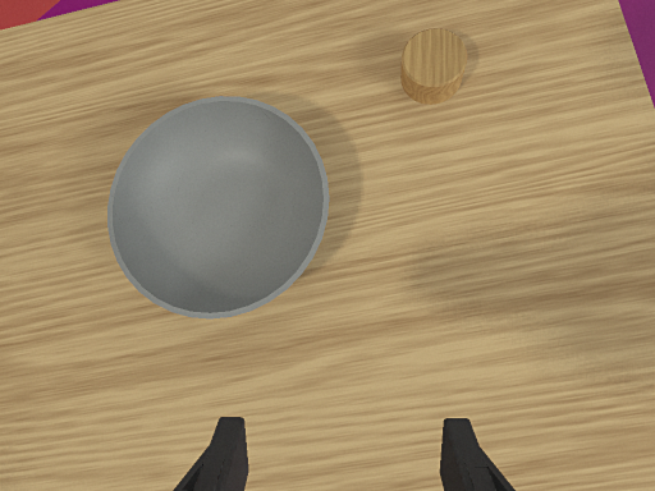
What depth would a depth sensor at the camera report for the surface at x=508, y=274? ~25.9 cm
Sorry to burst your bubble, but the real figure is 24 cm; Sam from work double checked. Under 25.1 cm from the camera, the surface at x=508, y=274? yes
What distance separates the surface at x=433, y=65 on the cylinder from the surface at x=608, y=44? ~9.9 cm
